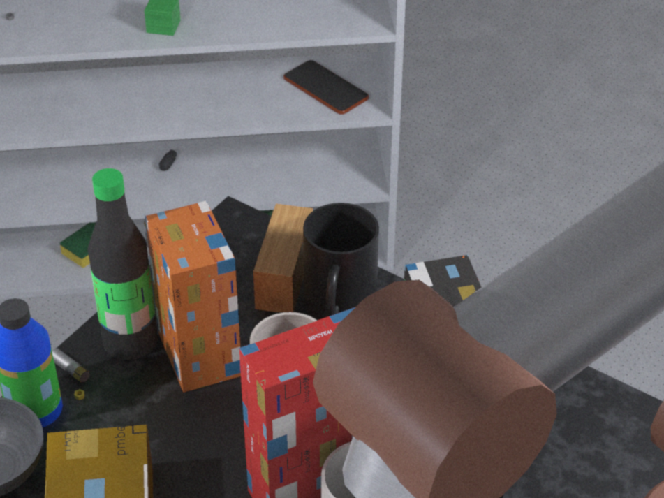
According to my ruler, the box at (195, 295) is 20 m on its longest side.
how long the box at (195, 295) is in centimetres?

I think there's been a mix-up: it looks like 20 cm, not 20 m.

